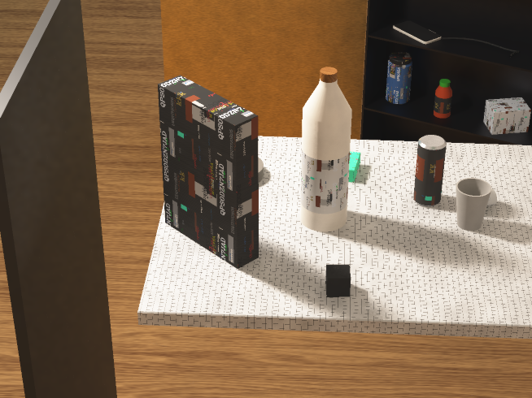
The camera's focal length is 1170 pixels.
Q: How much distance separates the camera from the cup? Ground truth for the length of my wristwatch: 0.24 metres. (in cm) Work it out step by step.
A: Actual size ≈ 9.8 cm
Opposite edges: (473, 178), (473, 230)
Size in pixels = 230 − 178 = 52 px
Distance = focal length × actual size / size in pixels = 1170 × 9.8 / 52 = 220.5 cm
